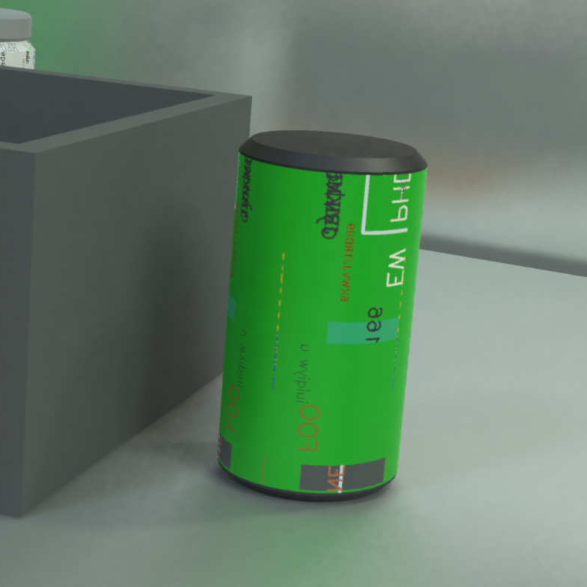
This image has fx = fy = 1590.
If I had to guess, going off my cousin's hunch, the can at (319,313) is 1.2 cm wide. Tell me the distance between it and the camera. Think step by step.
Actual span ≈ 6.4 cm
Endpoints: (227, 307), (411, 325)
Span in the image = √((411 - 227)² + (325 - 307)²) = 185 px
Depth = focal length · actual span / span in the image = 1590 · 6.4 / 185 = 55.0 cm
